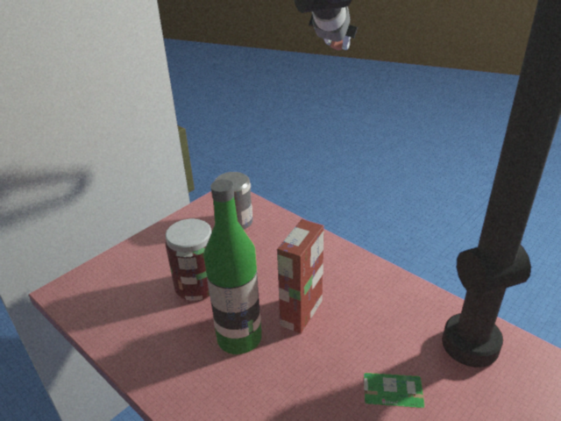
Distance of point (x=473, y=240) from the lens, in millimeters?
Roughly 2211 mm.

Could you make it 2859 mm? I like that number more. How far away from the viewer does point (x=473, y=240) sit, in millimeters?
Roughly 2211 mm.

